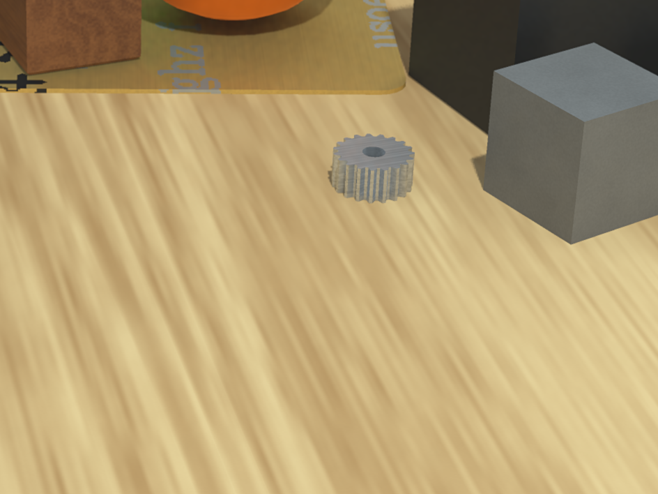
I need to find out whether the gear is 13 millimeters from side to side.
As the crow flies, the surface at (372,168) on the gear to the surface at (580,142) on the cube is 65 millimeters.
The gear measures 24 millimeters across.
